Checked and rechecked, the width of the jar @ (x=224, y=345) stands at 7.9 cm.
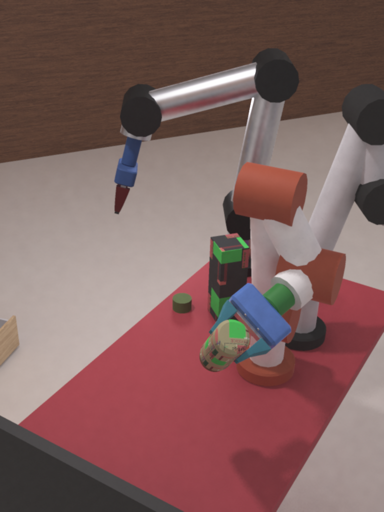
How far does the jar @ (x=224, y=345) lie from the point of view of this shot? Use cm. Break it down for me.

Actual size = 7.9 cm (from the question)
Edge pixels: (212, 334), (236, 358)
Apparent size = sqrt((236 - 212)^2 + (358 - 334)^2) = 34 px
Focal length: about 670 px
Distance = focal length * actual size / apparent size = 670 * 7.9 / 34 = 155.7 cm
